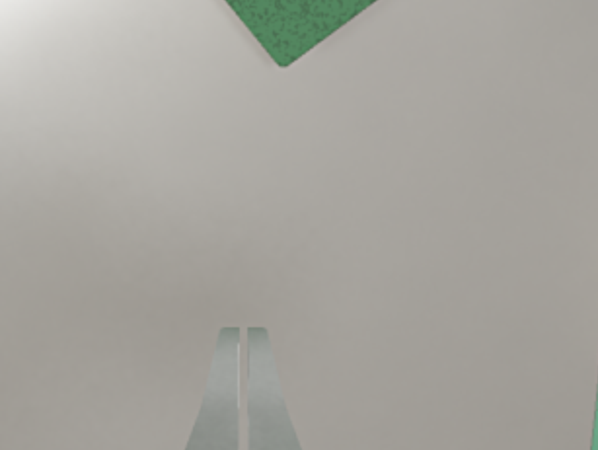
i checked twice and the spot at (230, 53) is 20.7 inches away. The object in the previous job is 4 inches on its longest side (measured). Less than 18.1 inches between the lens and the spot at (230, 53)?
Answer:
No
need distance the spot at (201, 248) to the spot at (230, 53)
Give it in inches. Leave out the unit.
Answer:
5.5
